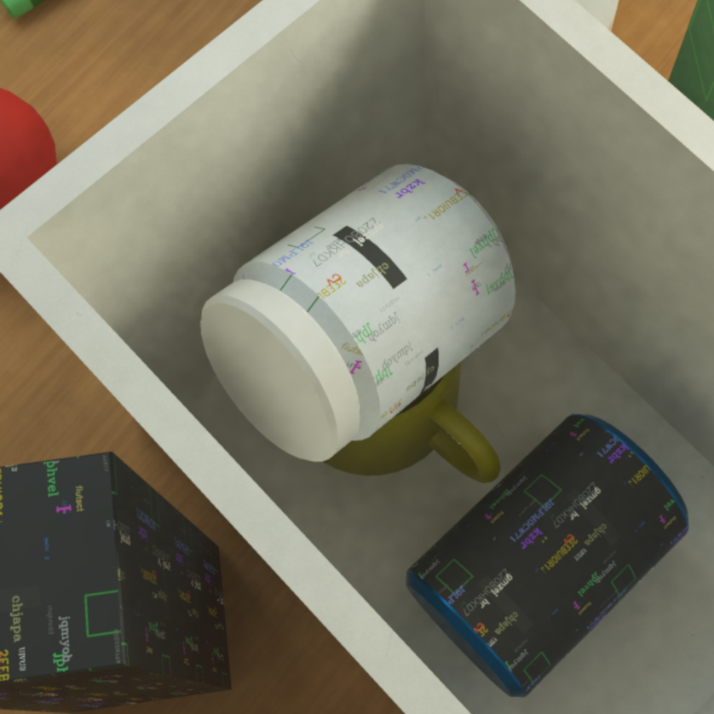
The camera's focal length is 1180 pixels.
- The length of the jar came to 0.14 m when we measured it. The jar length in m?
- No need to estimate: it's 0.14 m.
